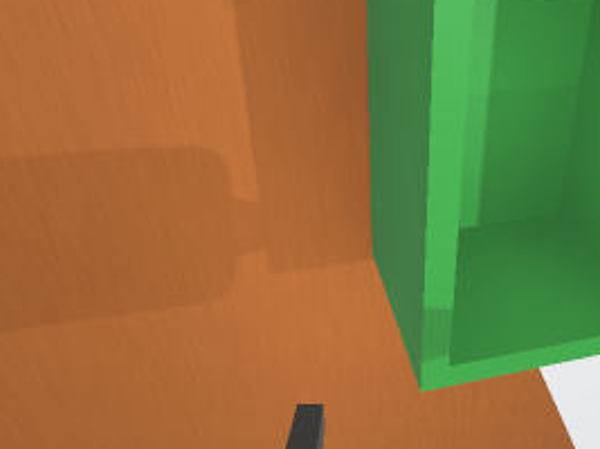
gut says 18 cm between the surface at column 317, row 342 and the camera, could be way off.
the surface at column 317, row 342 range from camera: 21 cm
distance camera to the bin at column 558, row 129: 16 cm
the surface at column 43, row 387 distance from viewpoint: 20 cm
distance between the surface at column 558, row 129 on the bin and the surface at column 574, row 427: 17 cm
